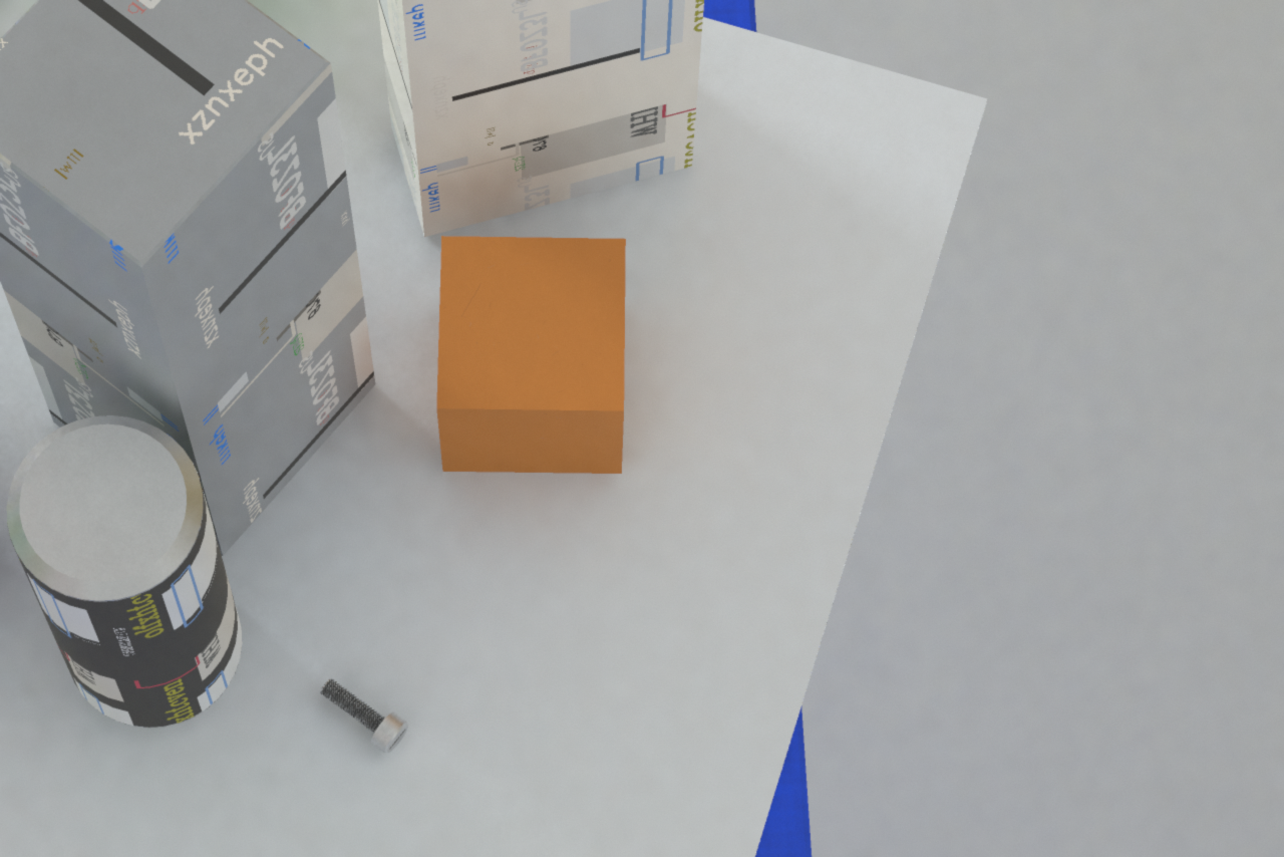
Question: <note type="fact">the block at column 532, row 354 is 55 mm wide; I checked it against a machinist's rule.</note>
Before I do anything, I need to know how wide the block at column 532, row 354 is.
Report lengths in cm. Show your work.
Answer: True size: about 5.5 cm, as given
No estimate is needed, so the answer is 5.5 cm.
